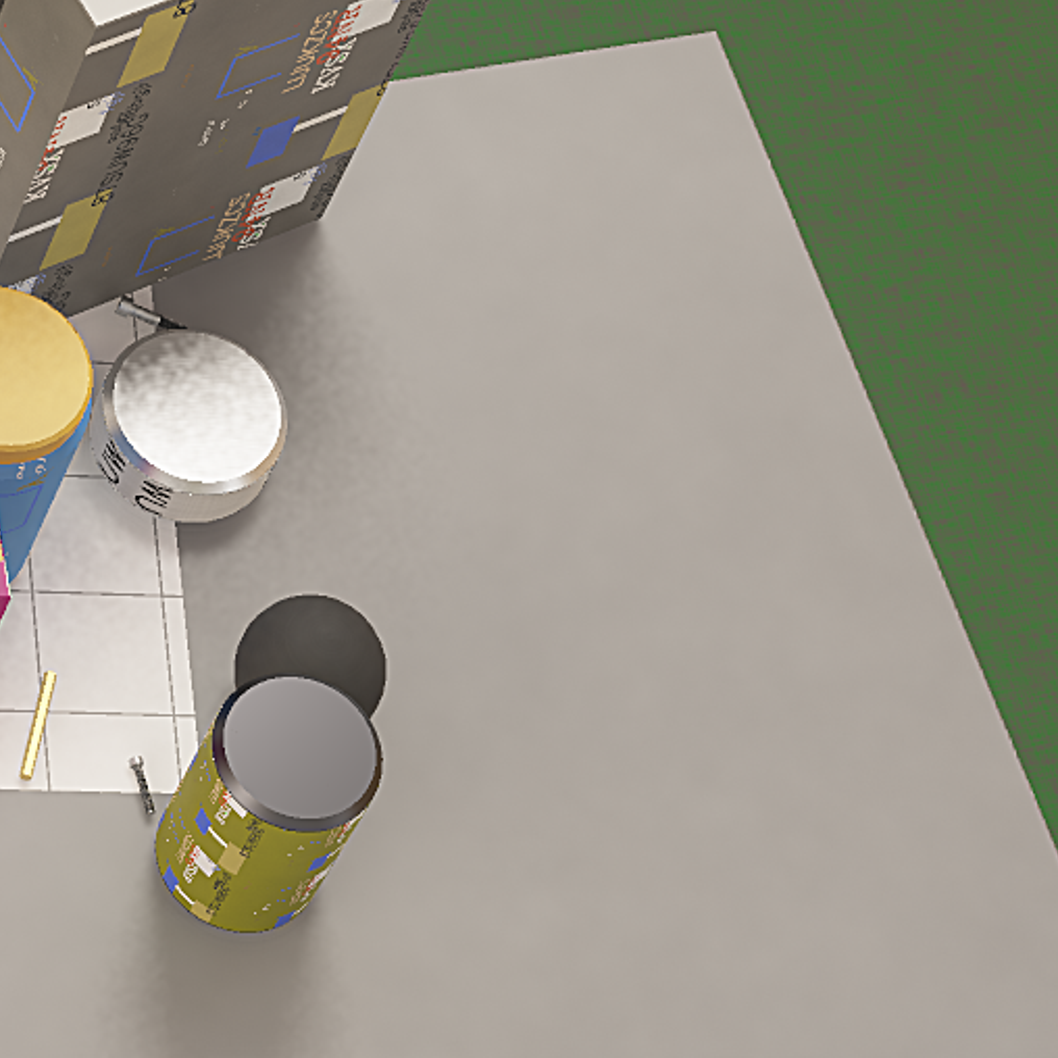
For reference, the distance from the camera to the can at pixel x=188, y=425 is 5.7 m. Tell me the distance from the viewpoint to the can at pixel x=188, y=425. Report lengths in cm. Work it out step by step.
Depth = 570.0 cm, as given
No estimate is needed, so the answer is 570.0 cm.
